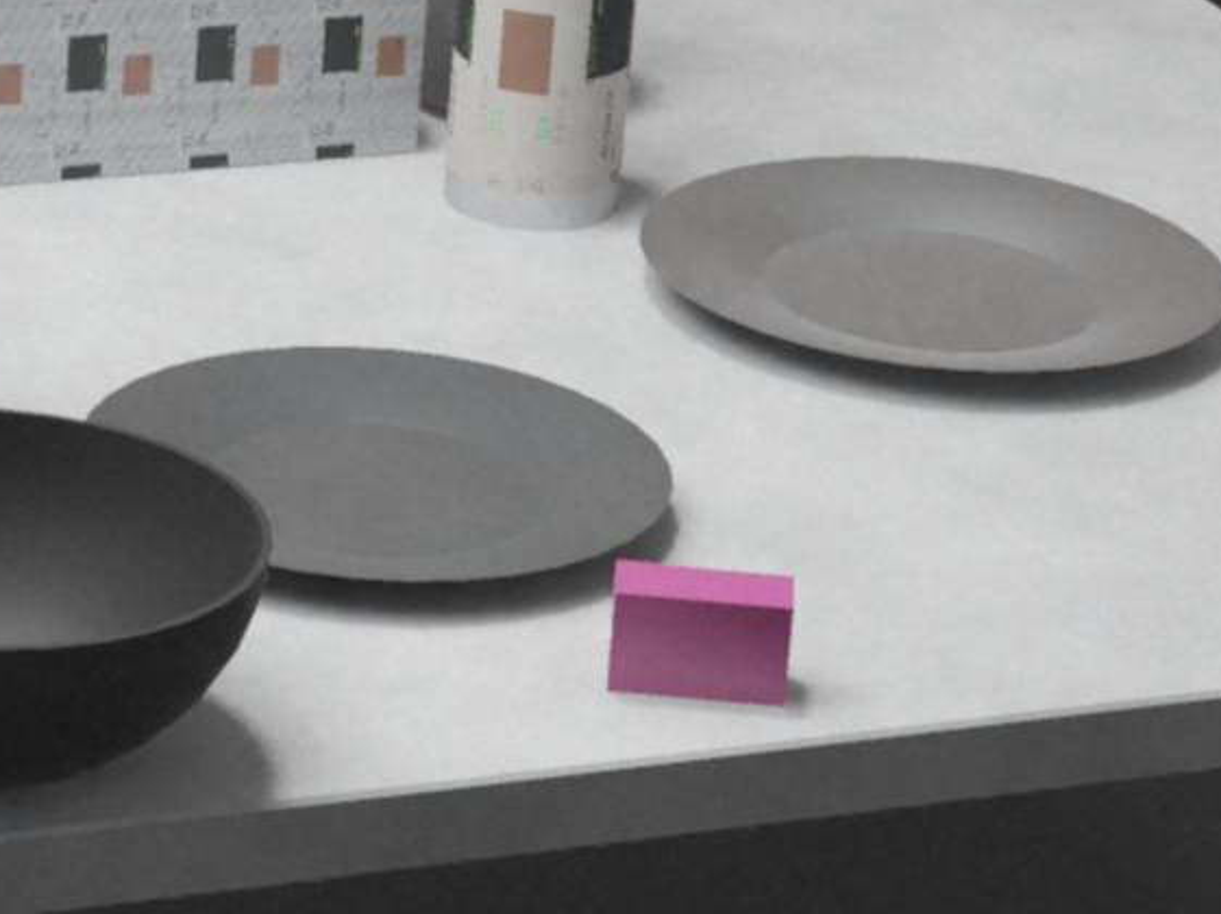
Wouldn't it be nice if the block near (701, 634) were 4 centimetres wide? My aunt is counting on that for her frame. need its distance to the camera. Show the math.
True size: about 5.8 cm
Edges: (613, 625), (790, 641)
Size in pixels = sqrt((790 - 613)^2 + (641 - 625)^2) = 178 px
Focal length: about 6210 px
Distance from the camera = focal length * true size / size in pixels = 6210 * 5.8 / 178 = 202.3 cm
